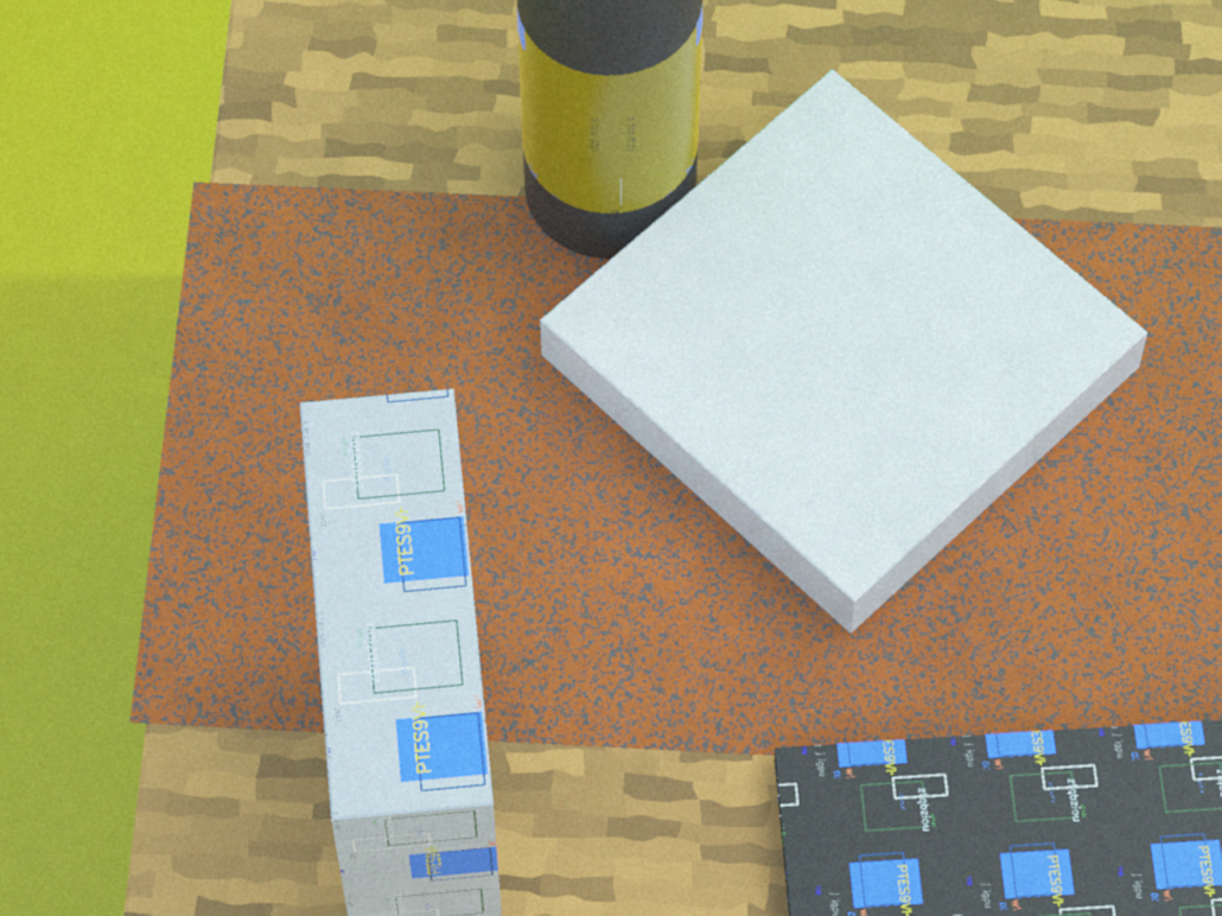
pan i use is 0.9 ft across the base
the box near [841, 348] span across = 0.6 ft.
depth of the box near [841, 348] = 5.6 ft.
